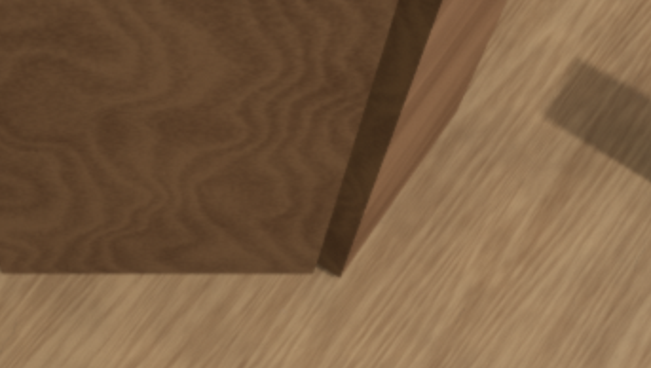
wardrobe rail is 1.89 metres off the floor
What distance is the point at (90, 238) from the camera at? ~0.617 metres
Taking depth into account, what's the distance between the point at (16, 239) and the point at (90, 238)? ~0.034 metres
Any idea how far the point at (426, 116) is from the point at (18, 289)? ~0.217 metres
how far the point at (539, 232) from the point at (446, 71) ~0.164 metres
